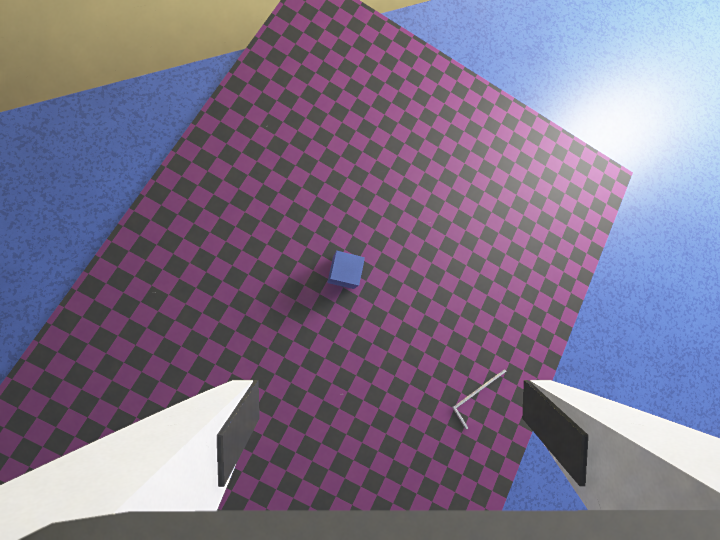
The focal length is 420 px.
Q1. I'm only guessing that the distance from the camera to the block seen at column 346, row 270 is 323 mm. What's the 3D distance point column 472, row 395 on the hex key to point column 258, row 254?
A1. 249 mm or so.

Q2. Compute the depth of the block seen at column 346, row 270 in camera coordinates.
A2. The block seen at column 346, row 270 sits about 386 mm away.

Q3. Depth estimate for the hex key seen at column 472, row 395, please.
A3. Somewhere near 414 mm.

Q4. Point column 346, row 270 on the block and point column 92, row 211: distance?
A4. The distance is about 237 mm.

